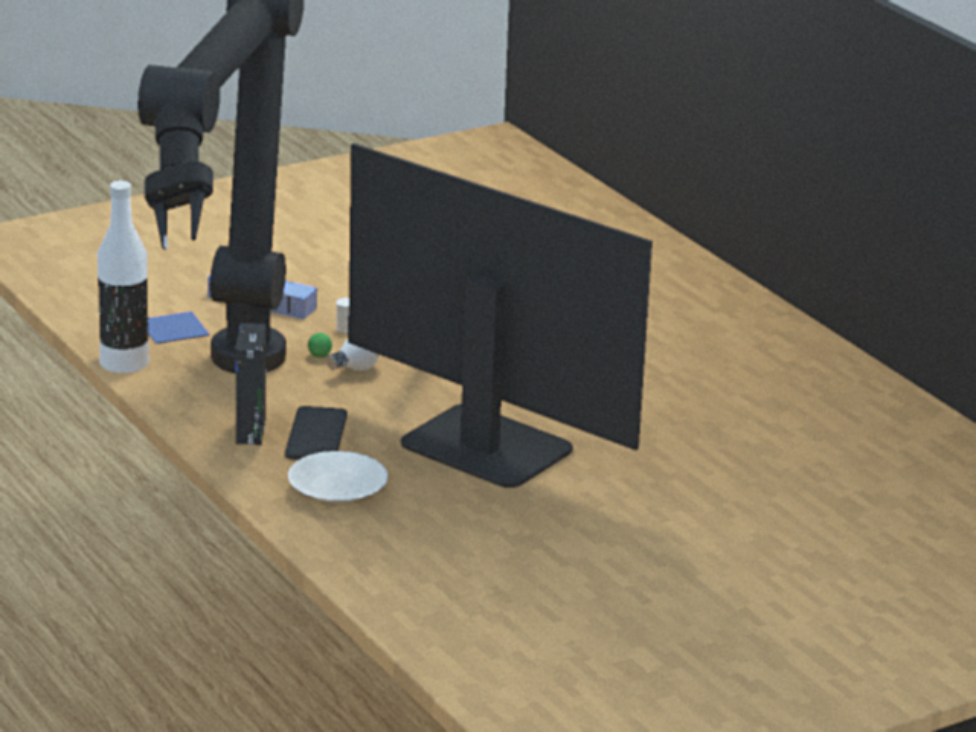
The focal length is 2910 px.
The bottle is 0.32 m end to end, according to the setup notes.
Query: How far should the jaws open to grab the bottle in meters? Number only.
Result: 0.08
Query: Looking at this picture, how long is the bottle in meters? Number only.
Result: 0.32
